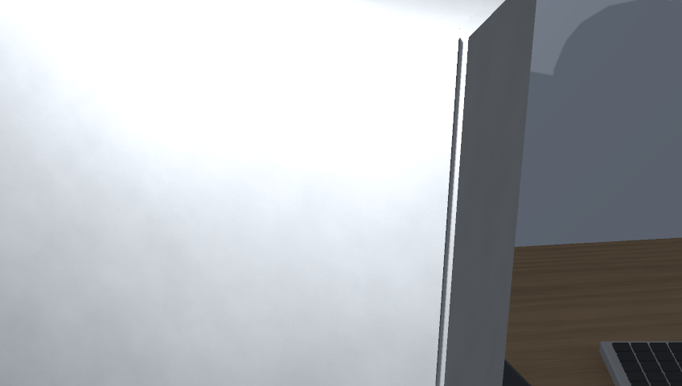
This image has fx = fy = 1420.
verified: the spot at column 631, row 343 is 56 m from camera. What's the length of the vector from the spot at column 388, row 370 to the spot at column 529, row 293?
27.9 in
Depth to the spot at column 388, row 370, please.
33.6 in
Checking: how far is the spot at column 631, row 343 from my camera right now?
That 56 m doesn't fit this picture. I'd estimate 55.5 in.
